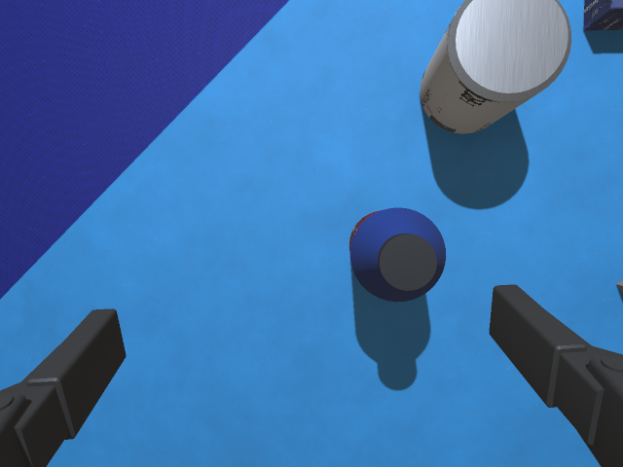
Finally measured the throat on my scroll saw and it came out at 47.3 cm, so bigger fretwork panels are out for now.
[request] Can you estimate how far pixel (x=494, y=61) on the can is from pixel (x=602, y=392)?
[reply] Roughly 23.3 cm.
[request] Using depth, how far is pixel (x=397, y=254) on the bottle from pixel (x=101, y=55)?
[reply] It's about 108.3 cm.
